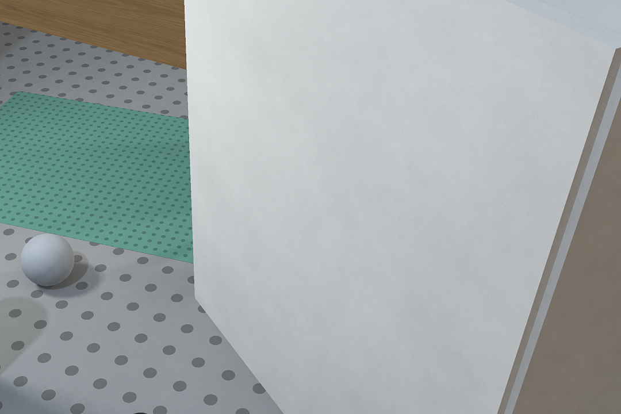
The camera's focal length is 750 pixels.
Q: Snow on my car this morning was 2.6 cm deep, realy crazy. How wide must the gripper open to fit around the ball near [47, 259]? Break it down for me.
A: Distance ≈ 60.6 cm
Edges: (23, 247), (71, 271)
Size in pixels = sqrt((71 - 23)^2 + (271 - 247)^2) = 54 px
Physical size = distance * size in pixels / focal length = 60.6 * 54 / 750 = 4.4 cm
